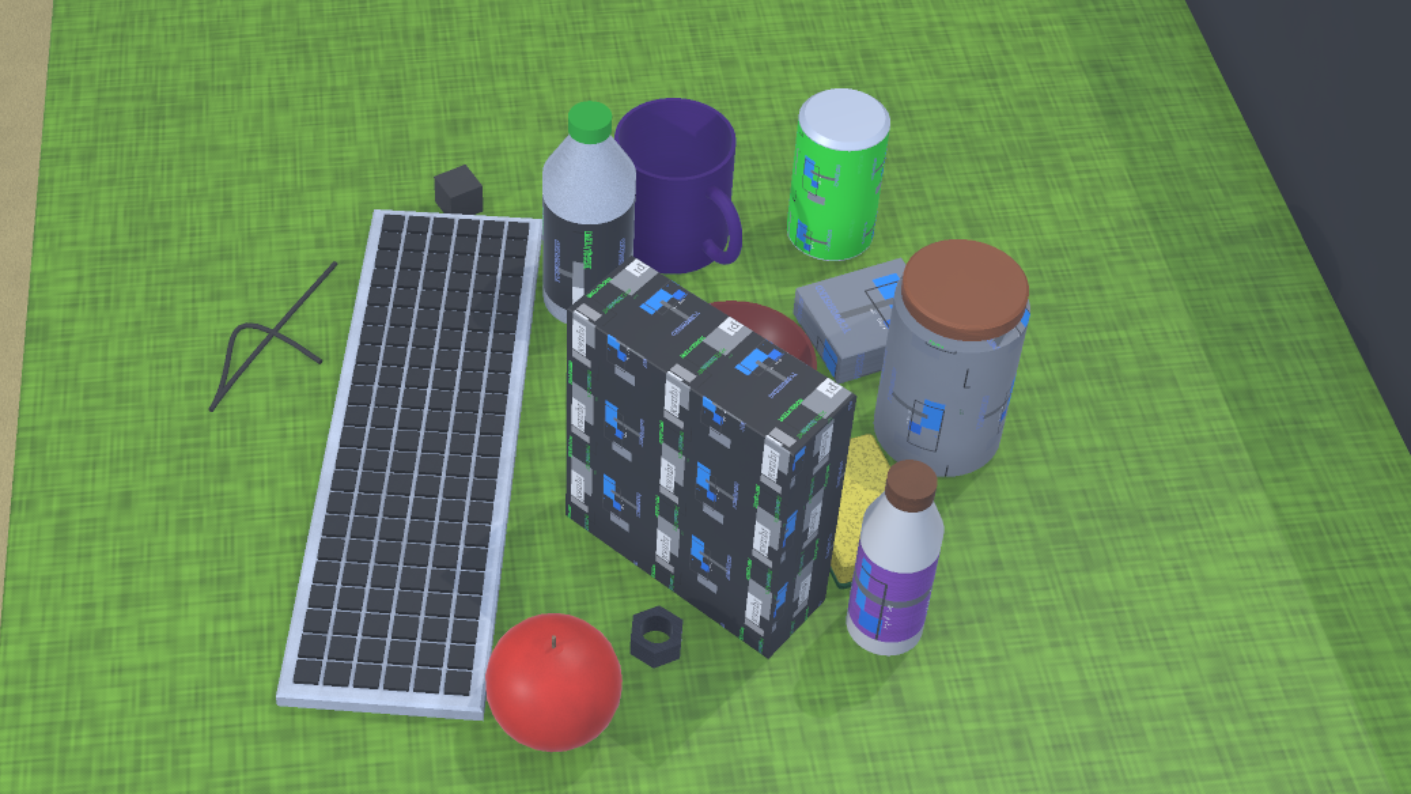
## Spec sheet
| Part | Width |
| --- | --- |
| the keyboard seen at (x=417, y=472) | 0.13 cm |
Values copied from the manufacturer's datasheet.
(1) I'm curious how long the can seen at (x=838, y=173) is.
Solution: 0.13 metres
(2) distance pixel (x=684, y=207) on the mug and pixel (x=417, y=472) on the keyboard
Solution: 0.28 metres
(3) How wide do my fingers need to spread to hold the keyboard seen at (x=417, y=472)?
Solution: That 0.13 cm doesn't fit this picture. I'd estimate 0.13 metres.
